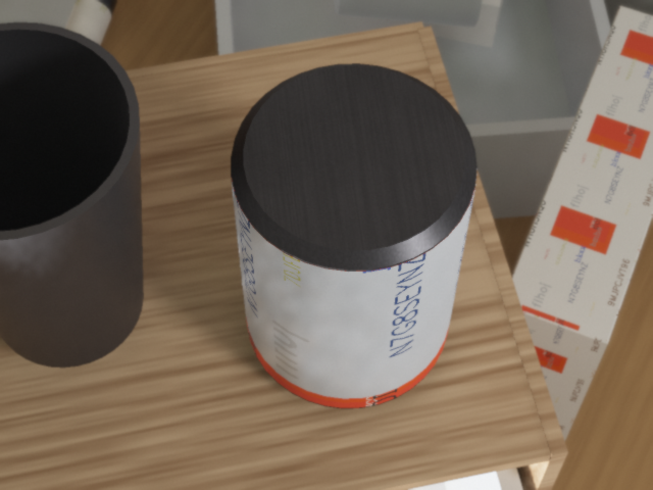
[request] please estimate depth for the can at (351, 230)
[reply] The camera is 37.7 centimeters from the can at (351, 230).
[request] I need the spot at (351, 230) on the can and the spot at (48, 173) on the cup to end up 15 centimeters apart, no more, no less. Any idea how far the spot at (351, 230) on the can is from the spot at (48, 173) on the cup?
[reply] Roughly 14.1 centimeters.
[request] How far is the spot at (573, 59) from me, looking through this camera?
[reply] Somewhere near 108.2 centimeters.
